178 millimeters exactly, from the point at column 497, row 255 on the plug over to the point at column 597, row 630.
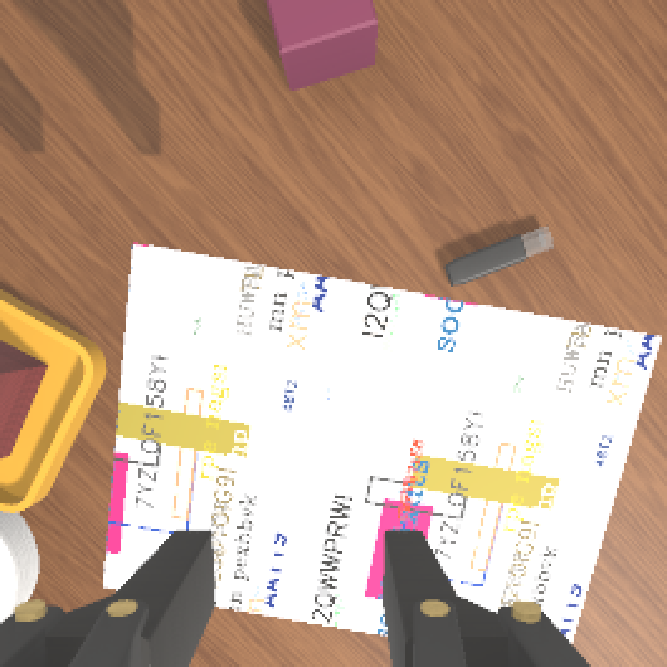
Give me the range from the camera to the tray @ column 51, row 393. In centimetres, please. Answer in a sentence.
It's 24 cm away.
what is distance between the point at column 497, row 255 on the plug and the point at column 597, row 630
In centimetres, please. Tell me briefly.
Straight line: 17.8 cm.
